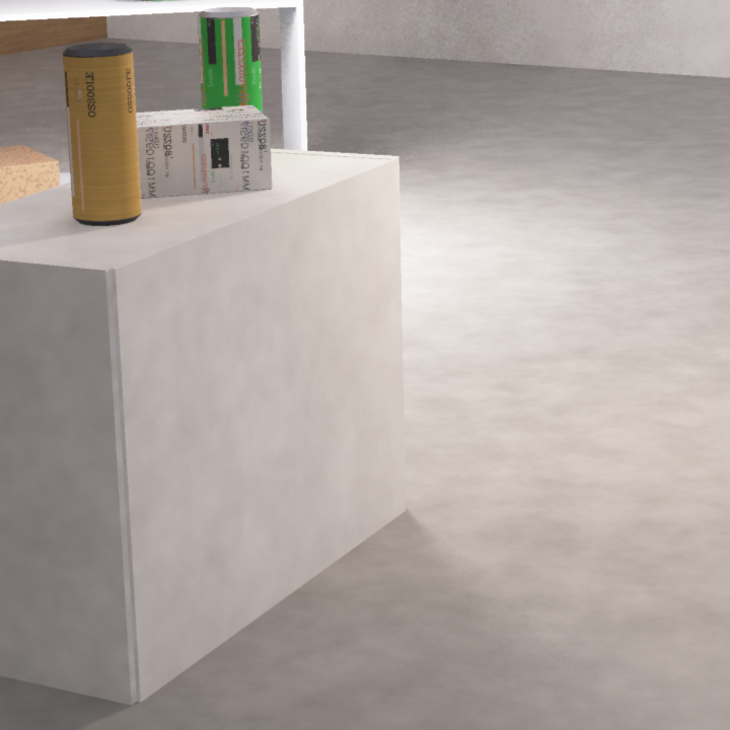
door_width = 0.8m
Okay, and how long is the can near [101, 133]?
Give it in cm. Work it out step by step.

Distance ≈ 152.4 cm
Edge pixels: (97, 42), (107, 225)
Size in the image = √((107 − 97)² + (225 − 42)²) = 183 px
Focal length ≈ 2020 px
Real size = distance × size in the image / focal length = 152.4 × 183 / 2020 = 13.8 cm
